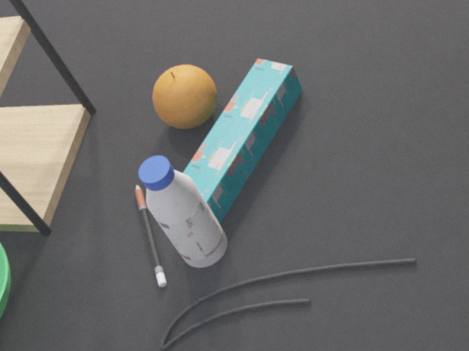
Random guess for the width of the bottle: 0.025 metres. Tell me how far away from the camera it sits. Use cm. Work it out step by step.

Physical size: about 4.8 cm
Edges: (159, 224), (203, 197)
Size in pixels = sqrt((203 - 159)^2 + (224 - 197)^2) = 52 px
Focal length: about 900 px
Distance from the camera = focal length * physical size / size in pixels = 900 * 4.8 / 52 = 83.1 cm
